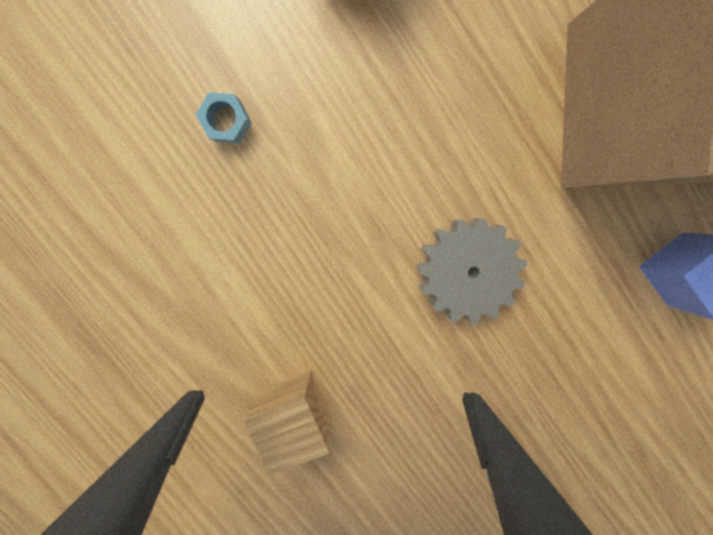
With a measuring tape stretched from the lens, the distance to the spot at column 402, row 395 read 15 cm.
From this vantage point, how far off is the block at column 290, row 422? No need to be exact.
The camera is 13 cm from the block at column 290, row 422.

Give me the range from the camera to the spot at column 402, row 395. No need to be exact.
Depth: 15 cm.

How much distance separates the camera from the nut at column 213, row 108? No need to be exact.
13 cm from the camera.

